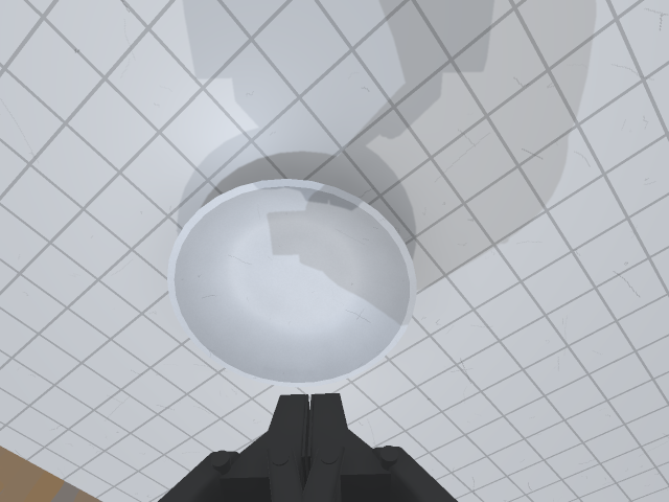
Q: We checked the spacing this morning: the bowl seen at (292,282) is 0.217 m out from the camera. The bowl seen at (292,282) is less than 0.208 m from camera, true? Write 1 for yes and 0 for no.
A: 0
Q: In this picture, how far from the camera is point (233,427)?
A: Depth: 0.277 m.
